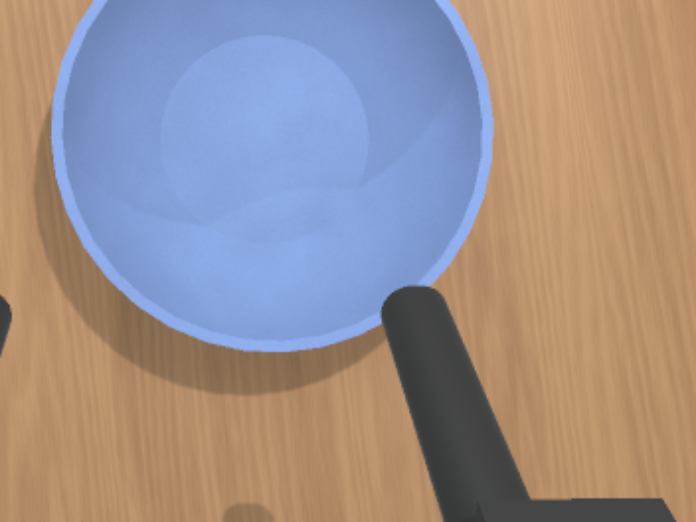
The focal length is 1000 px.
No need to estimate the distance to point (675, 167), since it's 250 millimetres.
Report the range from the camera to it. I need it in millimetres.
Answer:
250 millimetres
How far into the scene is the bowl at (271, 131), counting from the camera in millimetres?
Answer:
231 millimetres
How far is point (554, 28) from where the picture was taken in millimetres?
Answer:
244 millimetres
